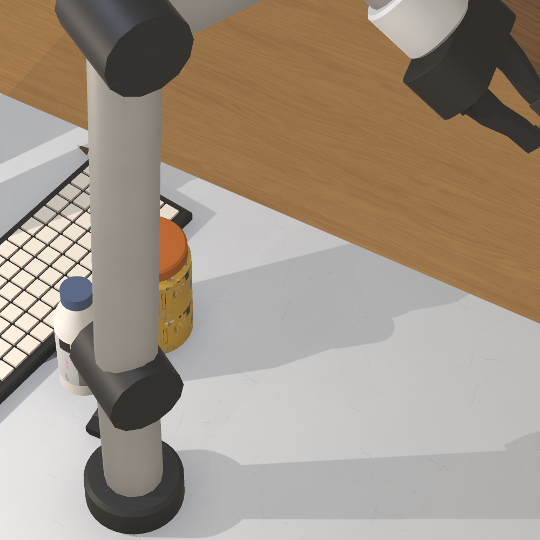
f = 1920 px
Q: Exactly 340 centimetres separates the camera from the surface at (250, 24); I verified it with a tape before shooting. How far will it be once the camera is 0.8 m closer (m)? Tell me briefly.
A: It works out to 2.6 m.
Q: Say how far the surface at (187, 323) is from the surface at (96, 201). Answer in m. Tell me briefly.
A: 0.42 m
